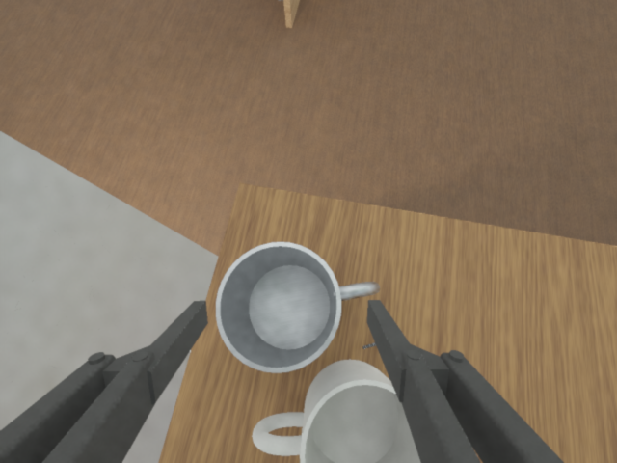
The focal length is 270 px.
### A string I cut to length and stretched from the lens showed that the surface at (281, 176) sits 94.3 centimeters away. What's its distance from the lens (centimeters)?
94.3 centimeters.

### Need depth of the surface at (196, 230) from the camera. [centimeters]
89.2 centimeters.

